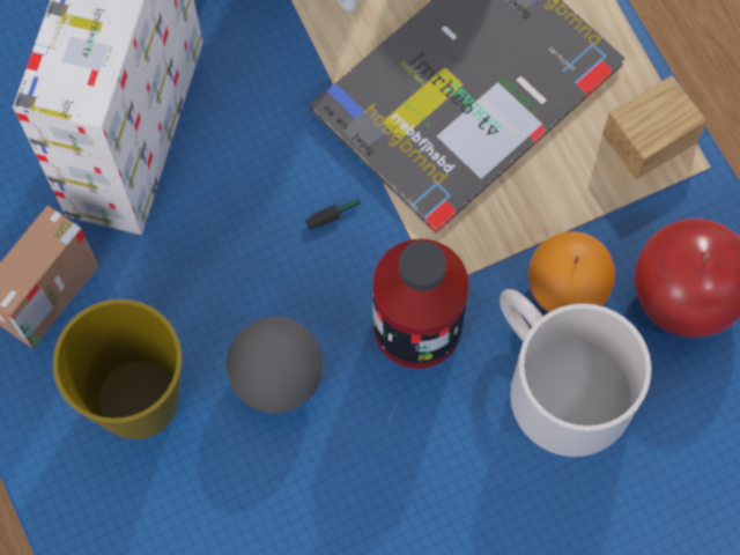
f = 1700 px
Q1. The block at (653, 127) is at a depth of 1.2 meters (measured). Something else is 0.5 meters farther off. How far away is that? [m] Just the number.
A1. 1.7

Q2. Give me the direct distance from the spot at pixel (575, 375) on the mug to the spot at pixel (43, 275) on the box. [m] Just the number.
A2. 0.369

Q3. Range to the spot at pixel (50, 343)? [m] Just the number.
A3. 1.192

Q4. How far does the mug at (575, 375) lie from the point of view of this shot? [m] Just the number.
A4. 1.179

